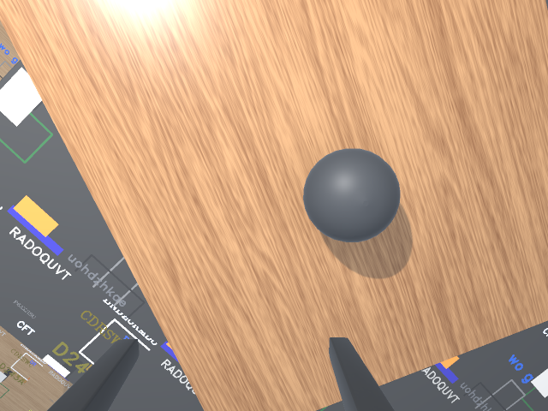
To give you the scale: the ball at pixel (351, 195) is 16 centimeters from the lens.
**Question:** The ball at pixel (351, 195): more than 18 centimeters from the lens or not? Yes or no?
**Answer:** no

